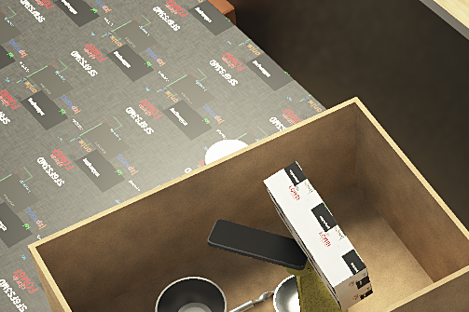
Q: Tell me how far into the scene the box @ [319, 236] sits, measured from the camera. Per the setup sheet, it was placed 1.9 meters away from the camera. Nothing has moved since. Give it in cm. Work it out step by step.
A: Distance = 190.0 cm (given)
So the depth is 190.0 cm.
